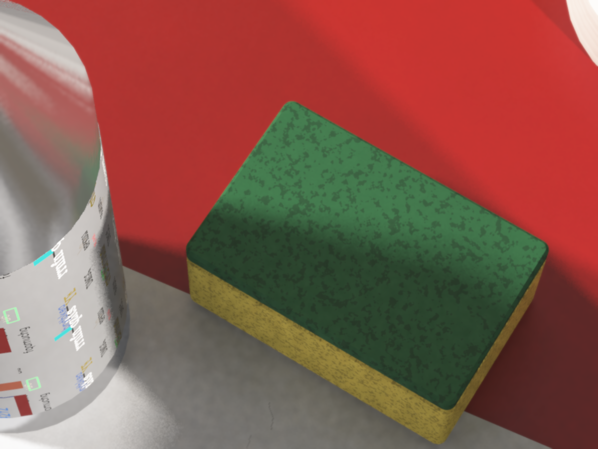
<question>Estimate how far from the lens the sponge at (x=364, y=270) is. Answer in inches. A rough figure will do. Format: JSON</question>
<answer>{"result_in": 23}</answer>
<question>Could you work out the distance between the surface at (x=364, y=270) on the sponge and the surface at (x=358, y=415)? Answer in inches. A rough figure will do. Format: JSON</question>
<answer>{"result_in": 2}</answer>
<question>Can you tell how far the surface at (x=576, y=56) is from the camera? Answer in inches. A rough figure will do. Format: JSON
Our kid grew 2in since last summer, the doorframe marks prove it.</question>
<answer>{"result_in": 26}</answer>
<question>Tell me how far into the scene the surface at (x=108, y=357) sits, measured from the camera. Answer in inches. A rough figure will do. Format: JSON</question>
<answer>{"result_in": 24}</answer>
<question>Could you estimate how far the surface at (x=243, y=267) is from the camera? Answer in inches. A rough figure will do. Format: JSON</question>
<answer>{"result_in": 23}</answer>
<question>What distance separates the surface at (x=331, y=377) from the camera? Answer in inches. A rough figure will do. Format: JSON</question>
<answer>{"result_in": 24}</answer>
